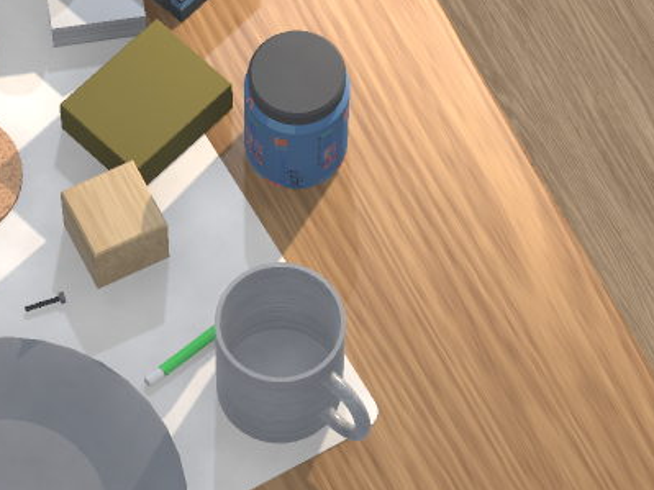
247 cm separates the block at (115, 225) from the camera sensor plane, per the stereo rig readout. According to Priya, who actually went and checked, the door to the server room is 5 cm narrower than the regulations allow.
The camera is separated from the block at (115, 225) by 247 cm.
